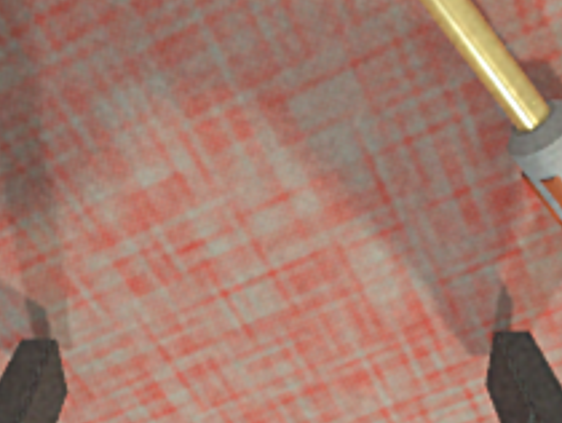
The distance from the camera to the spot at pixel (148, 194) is 17.2 cm.
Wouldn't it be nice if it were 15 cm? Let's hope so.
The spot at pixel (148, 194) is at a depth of 17.2 cm.
